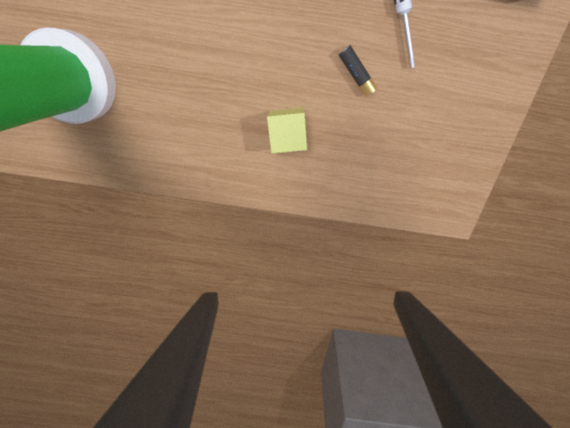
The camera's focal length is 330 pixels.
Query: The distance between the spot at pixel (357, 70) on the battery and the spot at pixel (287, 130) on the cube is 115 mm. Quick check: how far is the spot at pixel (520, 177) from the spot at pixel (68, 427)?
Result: 3517 mm
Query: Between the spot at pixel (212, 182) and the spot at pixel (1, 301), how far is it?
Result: 2286 mm
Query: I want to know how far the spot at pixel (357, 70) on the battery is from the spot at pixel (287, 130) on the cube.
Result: 115 mm
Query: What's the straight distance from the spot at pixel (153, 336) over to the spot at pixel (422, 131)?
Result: 2127 mm
